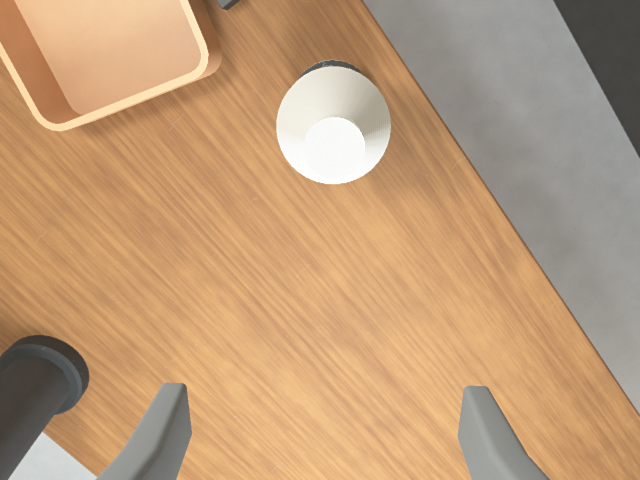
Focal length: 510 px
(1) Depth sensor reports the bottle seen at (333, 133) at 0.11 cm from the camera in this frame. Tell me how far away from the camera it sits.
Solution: It looks closer to 24.2 cm, so I'd double-check that 0.11 cm.
